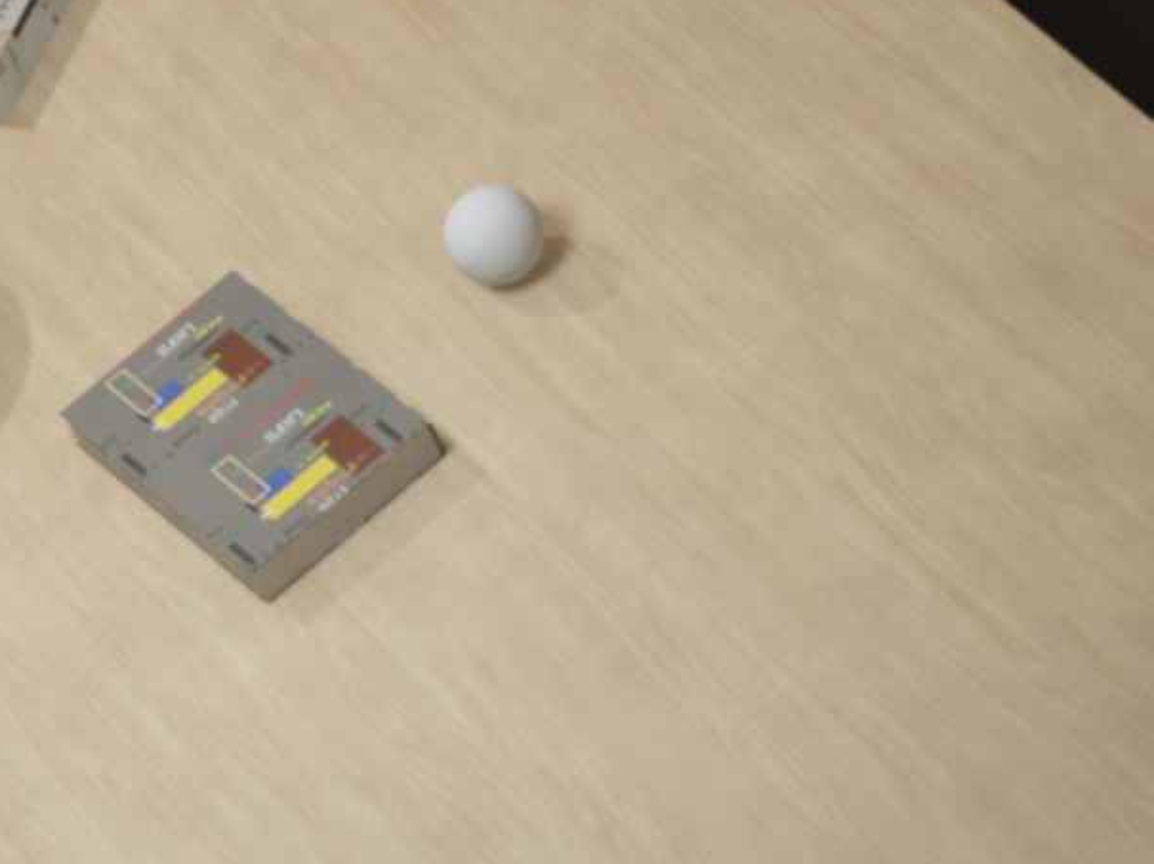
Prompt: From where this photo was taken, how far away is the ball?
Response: 3.65 meters.

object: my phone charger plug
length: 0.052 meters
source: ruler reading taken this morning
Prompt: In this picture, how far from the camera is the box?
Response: 3.96 meters.

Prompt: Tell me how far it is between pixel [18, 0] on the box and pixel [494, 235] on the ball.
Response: 0.43 meters.

